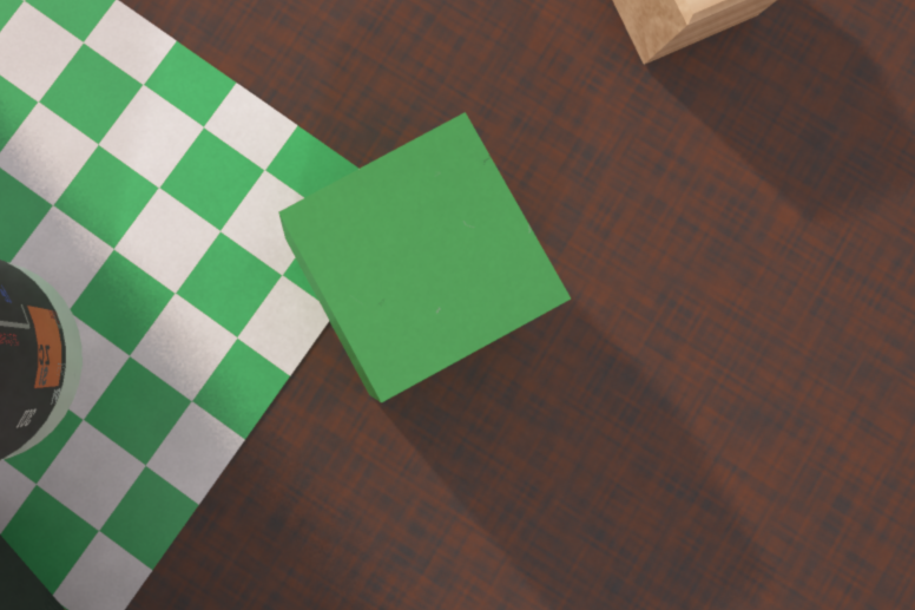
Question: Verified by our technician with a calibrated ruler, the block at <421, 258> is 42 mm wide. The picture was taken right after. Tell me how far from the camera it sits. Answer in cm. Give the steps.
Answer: True size ≈ 4.2 cm (given)
Opposite edges: (324, 310), (517, 205)
Size in the image = √((517 - 324)² + (310 - 205)²) = 220 px
Focal length ≈ 970 px
Depth = focal length · true size / size in the image = 970 · 4.2 / 220 = 18.5 cm
